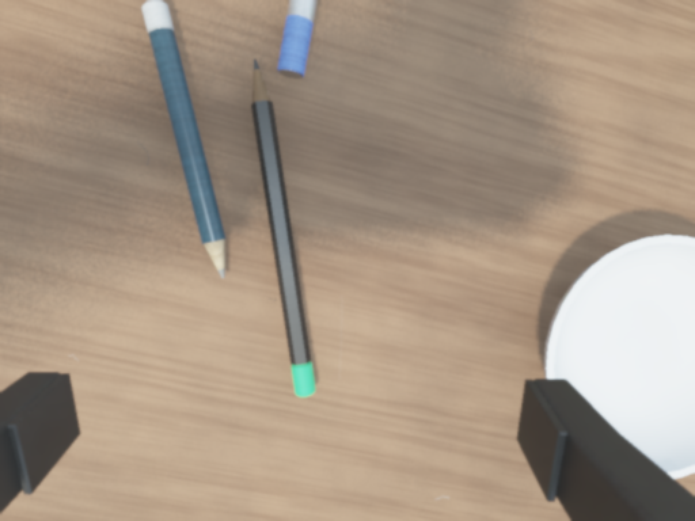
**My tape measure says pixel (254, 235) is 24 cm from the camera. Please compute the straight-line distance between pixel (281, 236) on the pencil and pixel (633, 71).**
20.5 cm

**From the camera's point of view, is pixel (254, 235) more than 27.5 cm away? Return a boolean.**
False

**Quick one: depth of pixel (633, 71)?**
25.9 cm

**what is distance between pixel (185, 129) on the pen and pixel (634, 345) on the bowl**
25.6 cm

